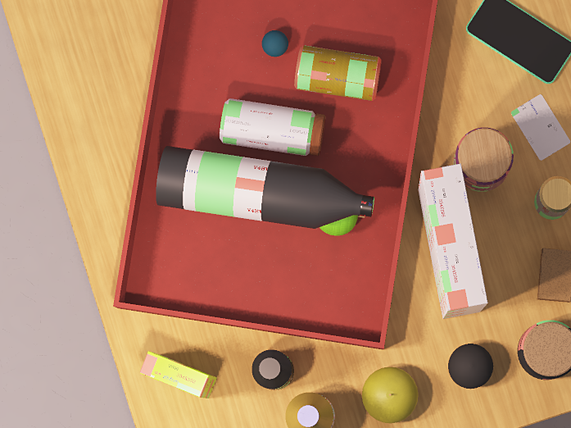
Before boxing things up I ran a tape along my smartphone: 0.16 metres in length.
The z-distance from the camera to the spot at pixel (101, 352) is 4.54 metres.
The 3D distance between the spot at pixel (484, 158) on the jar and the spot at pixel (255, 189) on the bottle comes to 0.33 metres.
